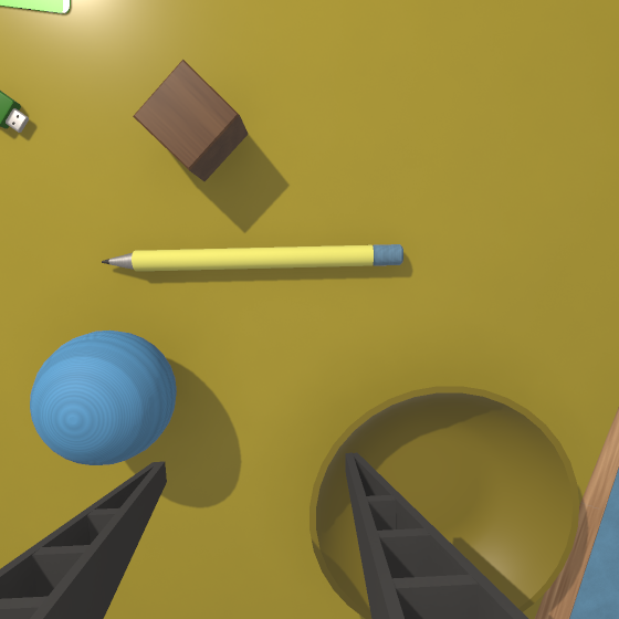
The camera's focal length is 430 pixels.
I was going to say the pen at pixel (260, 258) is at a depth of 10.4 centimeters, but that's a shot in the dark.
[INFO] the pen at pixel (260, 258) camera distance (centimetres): 20
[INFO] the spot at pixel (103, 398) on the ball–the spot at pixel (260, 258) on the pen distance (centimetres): 8.7
